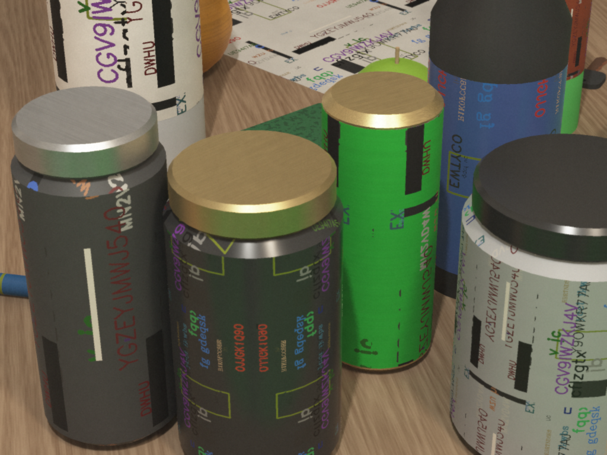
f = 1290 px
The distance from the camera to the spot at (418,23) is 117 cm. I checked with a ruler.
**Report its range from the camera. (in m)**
1.17 m

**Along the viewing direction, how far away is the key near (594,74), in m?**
1.06 m

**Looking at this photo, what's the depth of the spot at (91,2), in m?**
0.843 m

